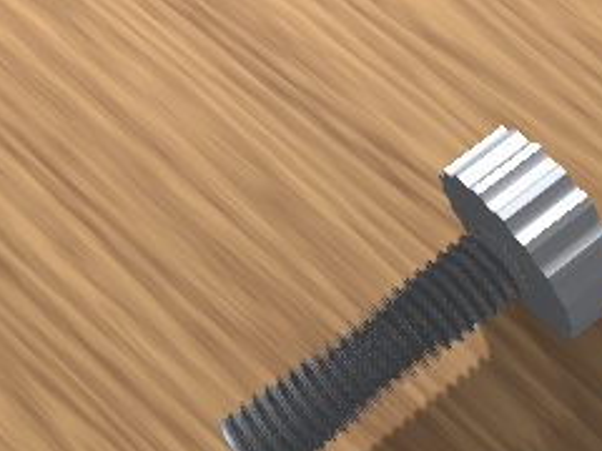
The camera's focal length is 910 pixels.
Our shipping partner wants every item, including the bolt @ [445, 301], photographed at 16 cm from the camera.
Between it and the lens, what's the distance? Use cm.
~19.5 cm
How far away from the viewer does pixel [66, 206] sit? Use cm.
~24.9 cm
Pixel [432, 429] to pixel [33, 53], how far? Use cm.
~15.1 cm
